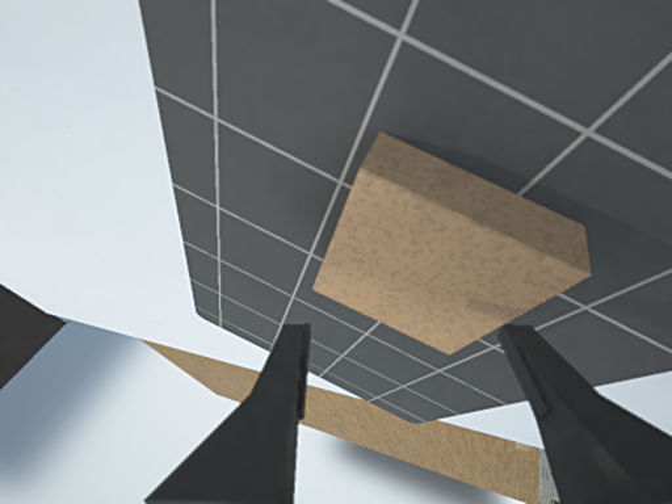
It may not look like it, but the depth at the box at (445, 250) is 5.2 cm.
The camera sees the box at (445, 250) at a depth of 5.2 cm.
